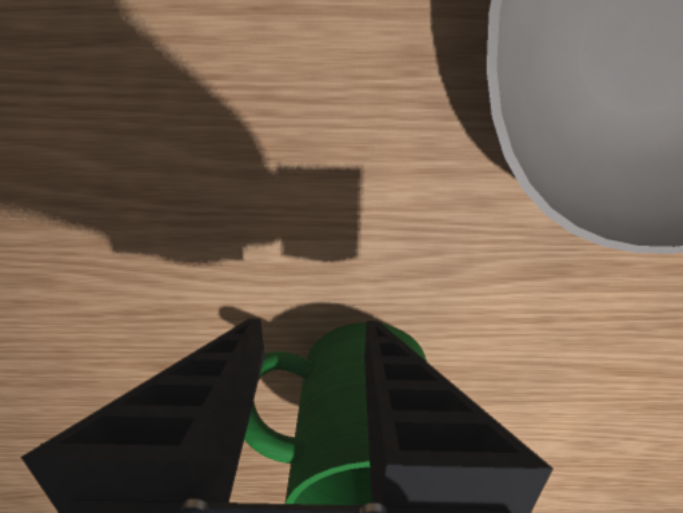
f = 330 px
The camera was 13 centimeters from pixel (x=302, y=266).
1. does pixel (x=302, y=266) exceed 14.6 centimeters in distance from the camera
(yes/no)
no
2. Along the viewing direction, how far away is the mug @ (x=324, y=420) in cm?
10.5
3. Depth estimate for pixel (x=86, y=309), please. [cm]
14
